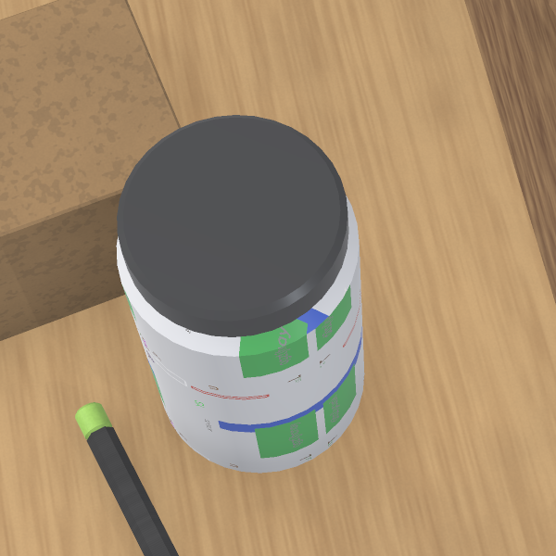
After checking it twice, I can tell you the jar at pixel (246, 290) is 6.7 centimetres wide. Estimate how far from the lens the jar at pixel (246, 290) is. 45.4 centimetres
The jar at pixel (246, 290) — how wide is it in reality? 6.7 centimetres
